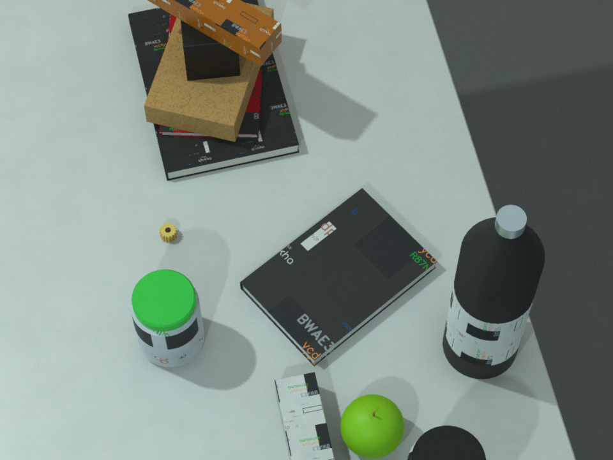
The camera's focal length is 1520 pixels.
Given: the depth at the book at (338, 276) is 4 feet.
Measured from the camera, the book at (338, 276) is 4 feet away.
